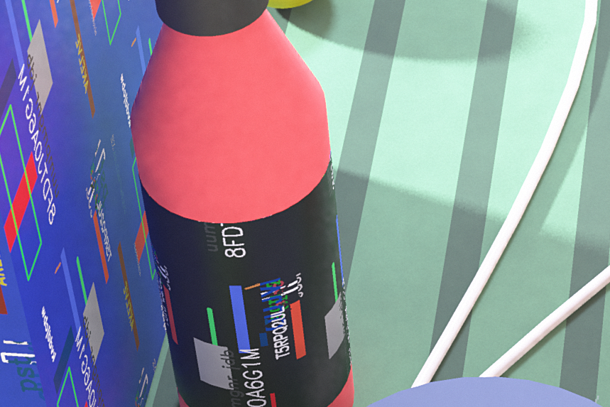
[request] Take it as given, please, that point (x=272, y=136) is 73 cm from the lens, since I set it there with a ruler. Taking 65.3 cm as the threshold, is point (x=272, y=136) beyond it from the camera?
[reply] Yes.
